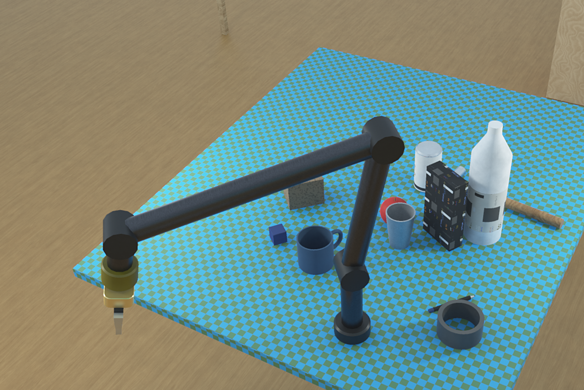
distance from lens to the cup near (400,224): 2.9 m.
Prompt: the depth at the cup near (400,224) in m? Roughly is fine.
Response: 2.9 m.

